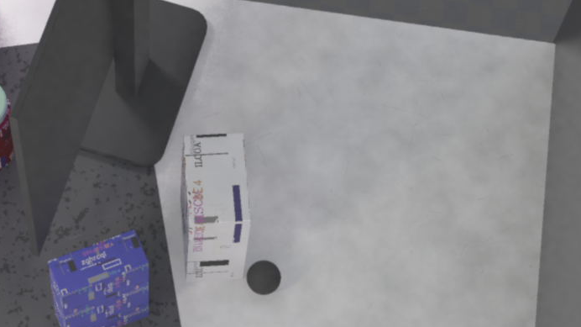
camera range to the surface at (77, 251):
1.8 meters
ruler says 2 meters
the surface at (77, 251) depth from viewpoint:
2 meters
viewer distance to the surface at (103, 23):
2.1 meters
